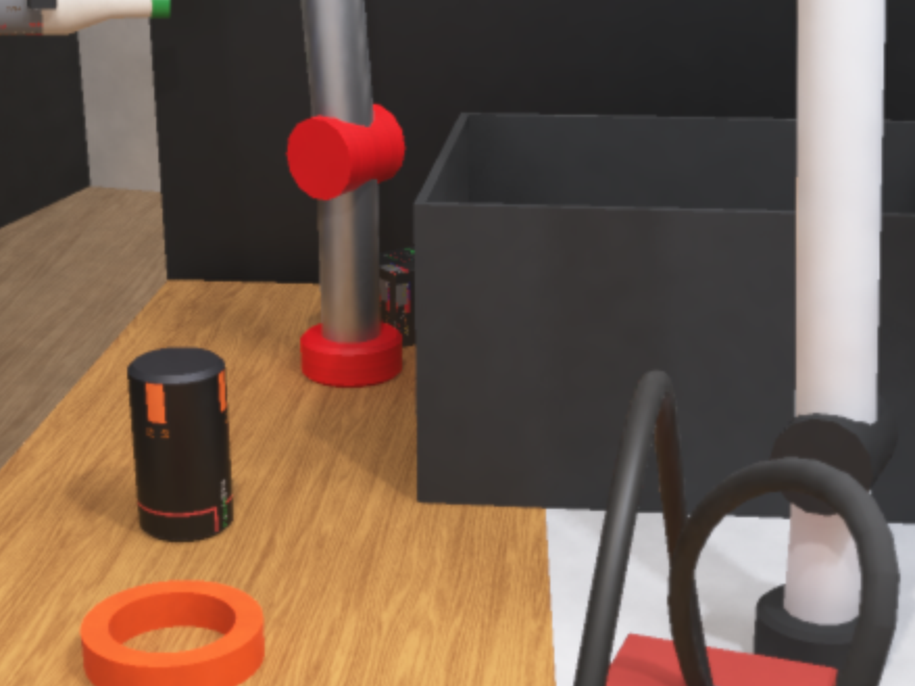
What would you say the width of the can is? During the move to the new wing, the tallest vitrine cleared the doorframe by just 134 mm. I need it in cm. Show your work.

Distance ~ 116.7 cm
Opposite edges: (133, 447), (227, 441)
Apparent span = sqrt((227 - 133)**2 + (447 - 441)**2) = 94 px
Focal length ~ 1730 px
Actual span = distance * apparent span / focal length = 116.7 * 94 / 1730 = 6.3 cm
